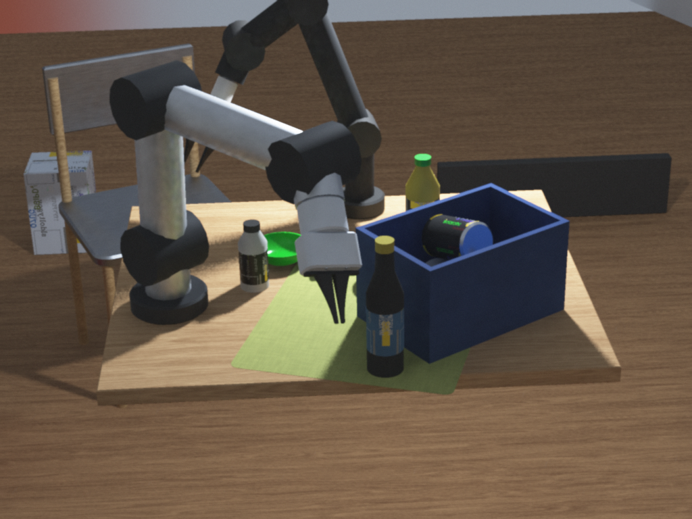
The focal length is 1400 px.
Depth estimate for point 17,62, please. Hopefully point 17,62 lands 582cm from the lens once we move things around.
640cm
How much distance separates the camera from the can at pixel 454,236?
234cm
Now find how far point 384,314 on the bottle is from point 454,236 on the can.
23cm
